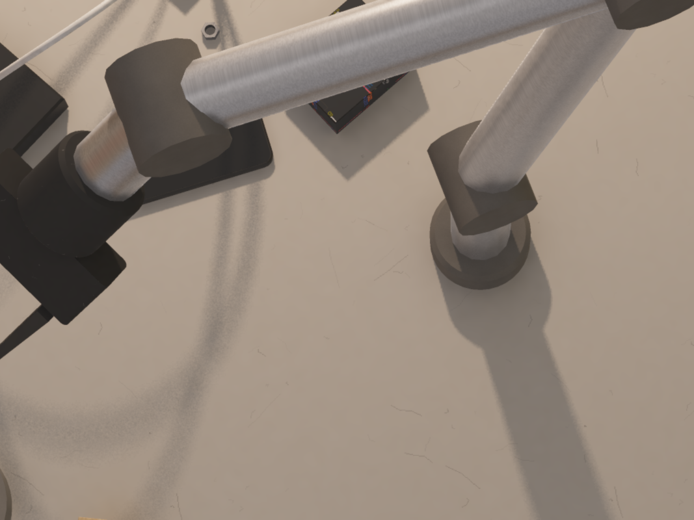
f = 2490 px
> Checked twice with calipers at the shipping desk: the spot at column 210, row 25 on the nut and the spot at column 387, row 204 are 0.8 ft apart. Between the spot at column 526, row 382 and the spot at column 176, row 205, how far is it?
It comes to 1.2 ft.
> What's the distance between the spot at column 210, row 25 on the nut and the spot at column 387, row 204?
No need to estimate: it's 0.8 ft.
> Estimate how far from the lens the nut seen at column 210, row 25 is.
The camera is 7.8 ft from the nut seen at column 210, row 25.
